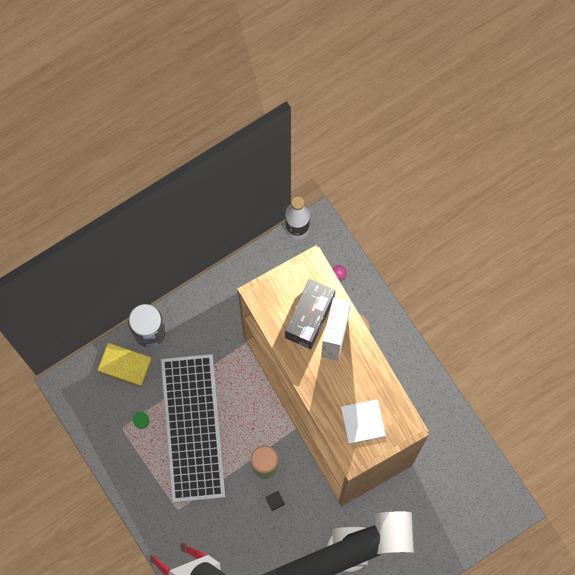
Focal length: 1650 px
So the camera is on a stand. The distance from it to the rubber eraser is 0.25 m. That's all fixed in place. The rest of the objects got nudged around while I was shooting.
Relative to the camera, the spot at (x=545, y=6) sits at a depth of 5.1 m.
